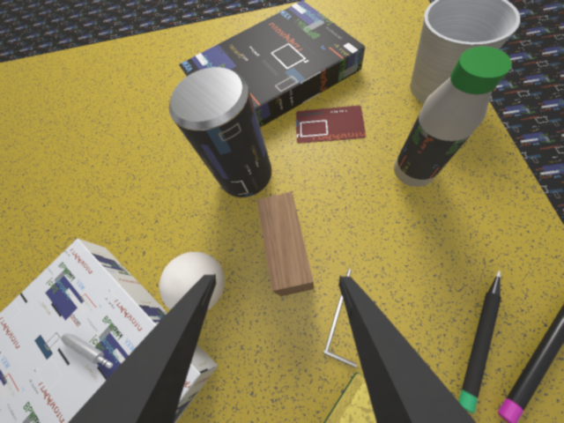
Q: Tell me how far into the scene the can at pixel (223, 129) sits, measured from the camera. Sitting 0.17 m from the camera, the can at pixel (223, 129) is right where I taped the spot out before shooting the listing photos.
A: 0.17 m.
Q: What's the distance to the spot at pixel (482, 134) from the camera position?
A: 0.258 m.
